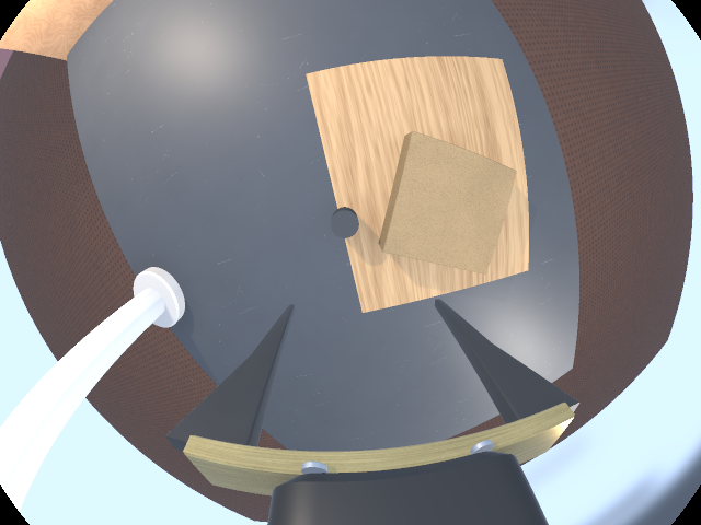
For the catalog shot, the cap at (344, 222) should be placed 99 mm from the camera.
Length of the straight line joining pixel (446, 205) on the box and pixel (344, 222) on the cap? approximately 104 mm
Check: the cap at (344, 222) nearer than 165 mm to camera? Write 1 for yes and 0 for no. 0
